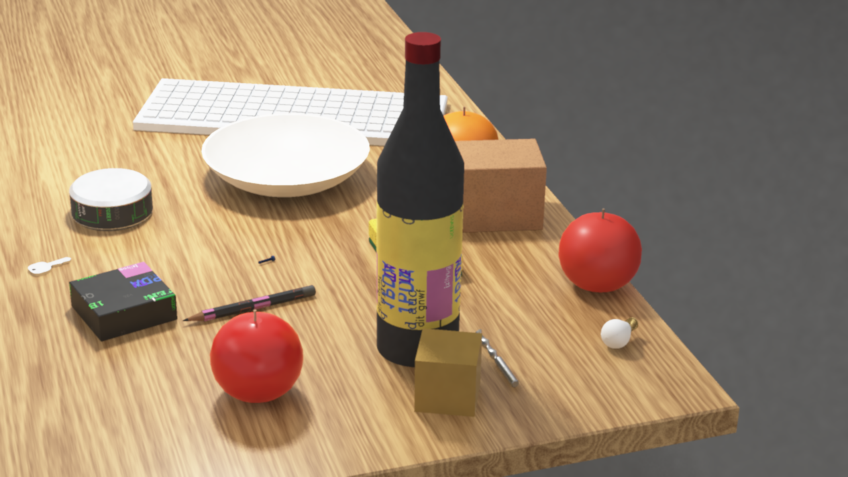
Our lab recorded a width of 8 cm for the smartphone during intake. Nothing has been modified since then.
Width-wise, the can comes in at 8 cm.
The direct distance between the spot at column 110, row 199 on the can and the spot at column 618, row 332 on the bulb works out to 55 cm.
